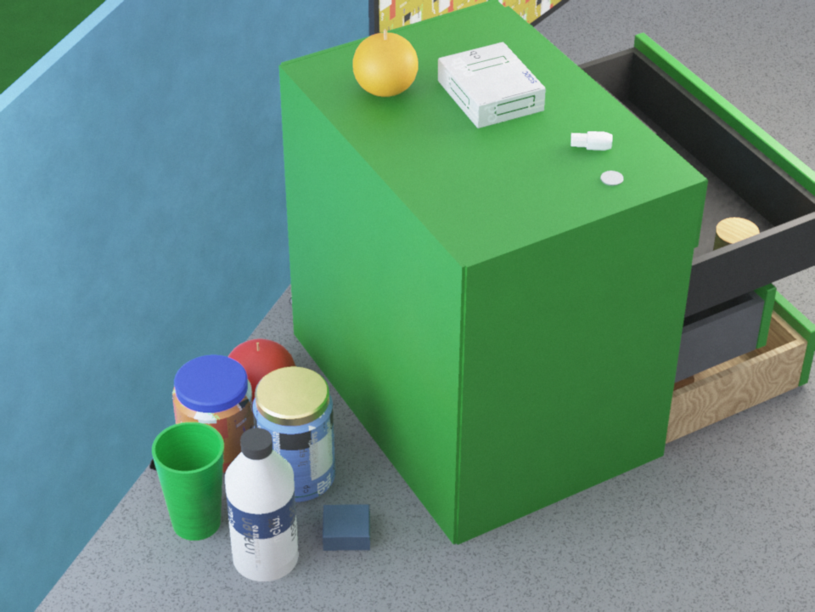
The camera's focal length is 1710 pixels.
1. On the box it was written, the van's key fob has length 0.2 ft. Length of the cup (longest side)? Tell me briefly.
Maybe 0.4 ft.
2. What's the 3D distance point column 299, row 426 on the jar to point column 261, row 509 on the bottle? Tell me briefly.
About 0.4 ft.
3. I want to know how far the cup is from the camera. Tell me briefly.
Maybe 5.4 ft.
